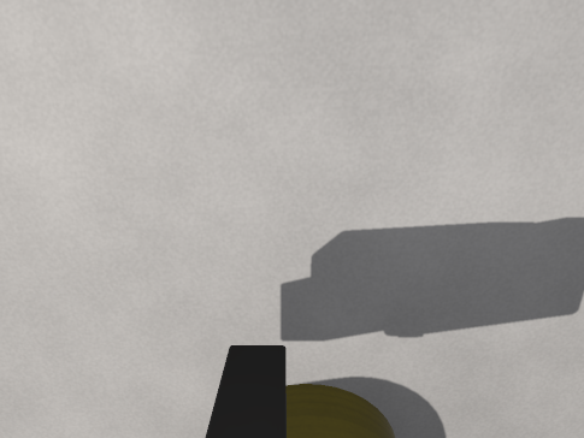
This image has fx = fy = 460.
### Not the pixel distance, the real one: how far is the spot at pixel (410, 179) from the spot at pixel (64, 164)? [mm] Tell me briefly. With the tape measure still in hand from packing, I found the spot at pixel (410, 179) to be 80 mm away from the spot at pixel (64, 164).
80 mm, as you mentioned.

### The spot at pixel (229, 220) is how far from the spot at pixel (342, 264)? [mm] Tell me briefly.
Straight line: 30 mm.

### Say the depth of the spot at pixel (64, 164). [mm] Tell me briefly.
Depth: 106 mm.

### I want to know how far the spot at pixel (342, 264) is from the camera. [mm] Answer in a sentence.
The depth is 117 mm.

